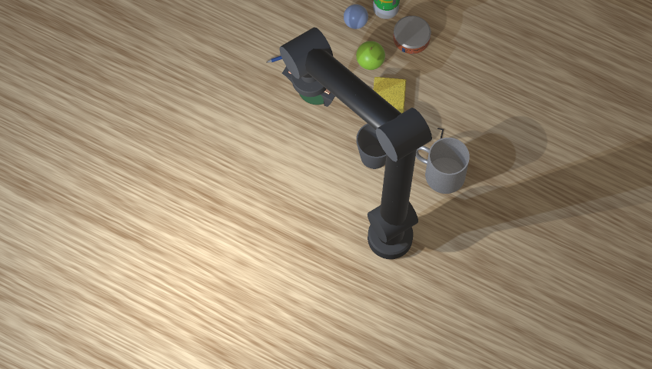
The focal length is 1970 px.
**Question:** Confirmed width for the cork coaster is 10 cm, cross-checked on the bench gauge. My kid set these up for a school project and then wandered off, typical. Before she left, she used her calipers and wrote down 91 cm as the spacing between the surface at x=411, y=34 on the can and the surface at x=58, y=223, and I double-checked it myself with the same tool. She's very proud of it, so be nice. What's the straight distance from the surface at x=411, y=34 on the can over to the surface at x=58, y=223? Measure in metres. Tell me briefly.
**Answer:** 0.91 metres

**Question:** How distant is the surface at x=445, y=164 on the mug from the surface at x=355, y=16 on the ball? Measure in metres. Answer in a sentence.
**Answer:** I get 0.4 metres.

